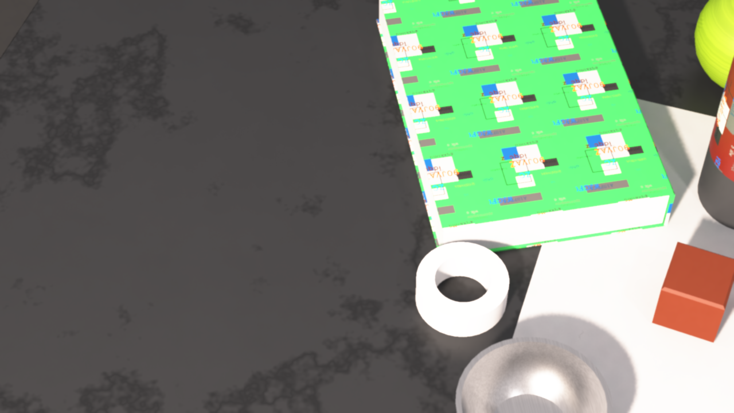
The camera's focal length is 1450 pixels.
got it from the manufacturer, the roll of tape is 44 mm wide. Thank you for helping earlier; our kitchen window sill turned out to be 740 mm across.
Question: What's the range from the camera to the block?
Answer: 683 mm

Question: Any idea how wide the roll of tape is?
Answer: 44 mm

